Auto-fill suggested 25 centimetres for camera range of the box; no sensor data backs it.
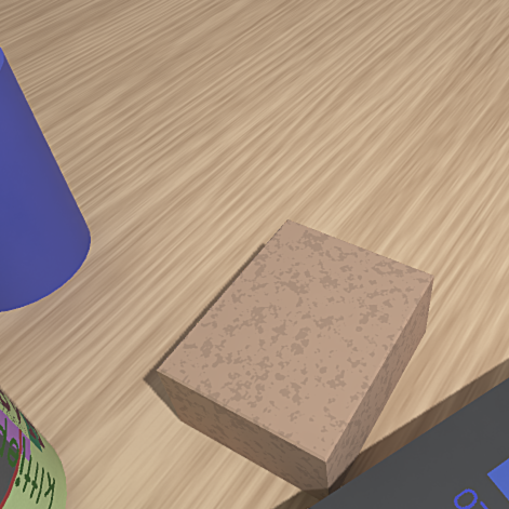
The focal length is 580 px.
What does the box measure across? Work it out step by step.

Depth ≈ 21.5 cm
Edge pixels: (217, 299), (389, 395)
Apparent span = sqrt((389 - 217)^2 + (395 - 299)^2) = 197 px
Actual span = depth * apparent span / focal length = 21.5 * 197 / 580 = 7.3 cm
